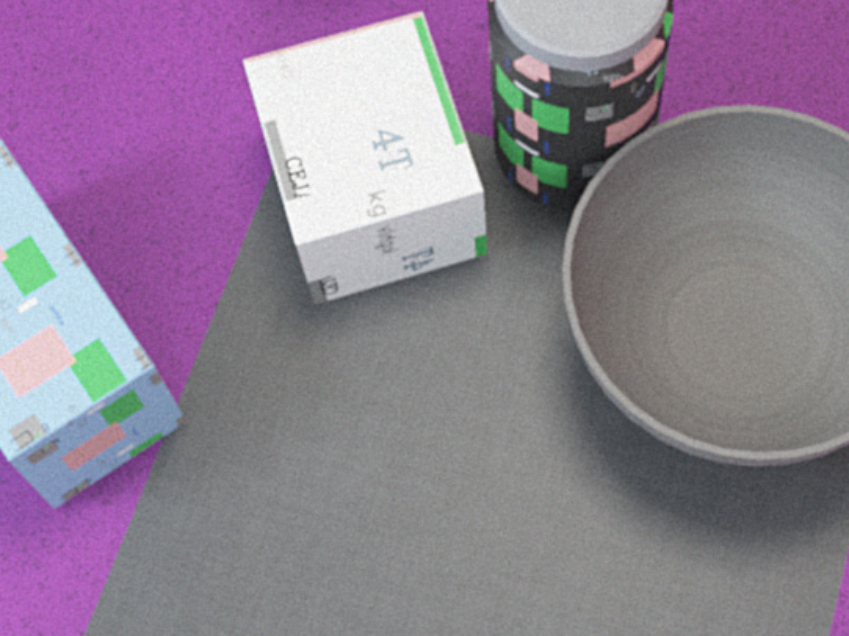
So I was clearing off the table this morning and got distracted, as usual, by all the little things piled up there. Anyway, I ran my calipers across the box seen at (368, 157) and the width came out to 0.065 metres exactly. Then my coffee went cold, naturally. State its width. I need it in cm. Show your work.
Real size = 6.5 cm (as stated)
Answer: 6.5 cm
